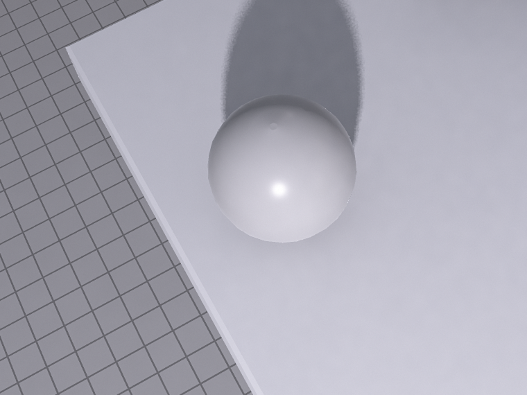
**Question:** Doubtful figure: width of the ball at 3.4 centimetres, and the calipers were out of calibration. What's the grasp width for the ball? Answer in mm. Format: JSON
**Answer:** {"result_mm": 55}

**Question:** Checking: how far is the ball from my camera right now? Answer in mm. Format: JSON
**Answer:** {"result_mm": 349}

